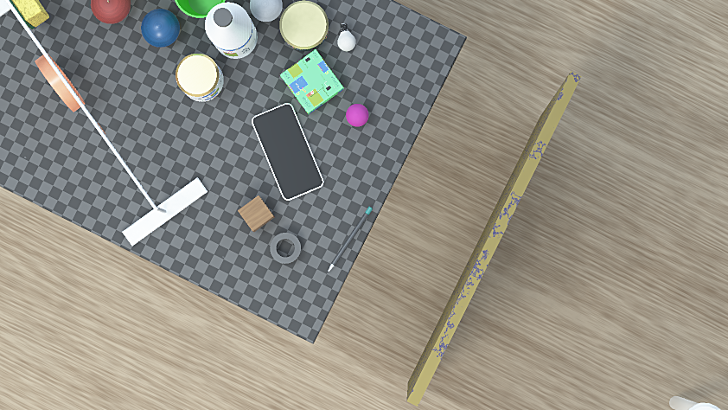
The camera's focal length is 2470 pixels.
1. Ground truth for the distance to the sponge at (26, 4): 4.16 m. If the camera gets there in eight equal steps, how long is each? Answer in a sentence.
Going by the figure you gave, it's 0.52 m.
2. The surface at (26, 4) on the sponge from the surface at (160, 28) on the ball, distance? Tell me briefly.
Straight line: 0.23 m.
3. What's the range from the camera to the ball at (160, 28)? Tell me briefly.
4.23 m from the camera.
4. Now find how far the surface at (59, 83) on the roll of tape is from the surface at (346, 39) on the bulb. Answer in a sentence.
I get 0.5 m.
